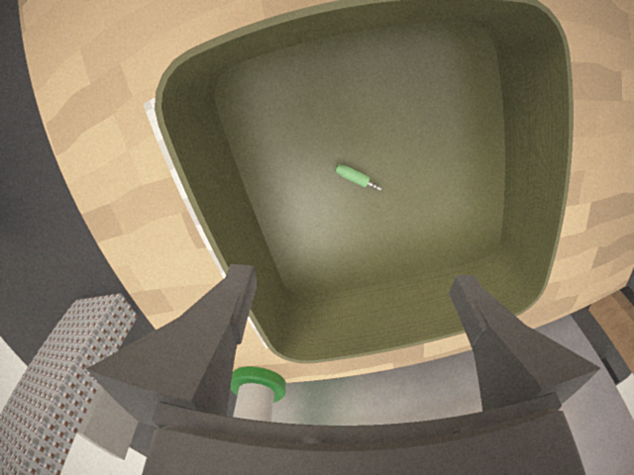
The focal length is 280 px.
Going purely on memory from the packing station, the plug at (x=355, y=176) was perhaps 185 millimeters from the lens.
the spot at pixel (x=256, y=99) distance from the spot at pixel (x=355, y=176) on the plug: 101 millimeters.
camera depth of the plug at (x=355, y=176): 224 millimeters.
